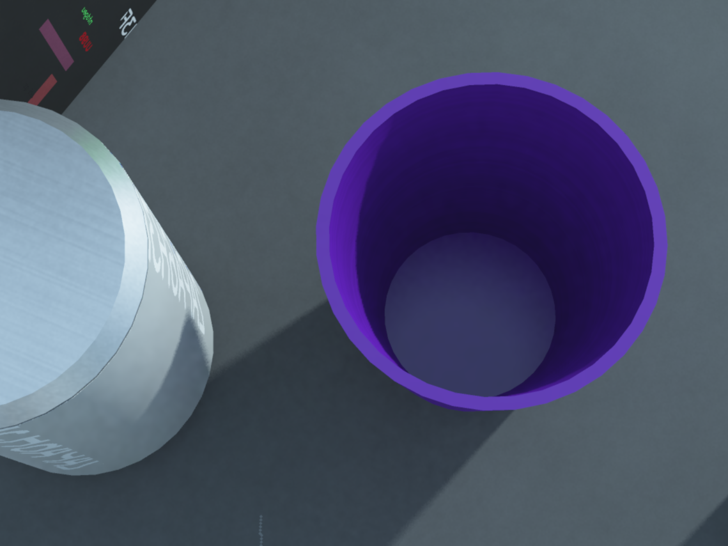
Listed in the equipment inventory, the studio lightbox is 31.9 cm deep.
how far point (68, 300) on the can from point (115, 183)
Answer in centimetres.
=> 2.7 cm
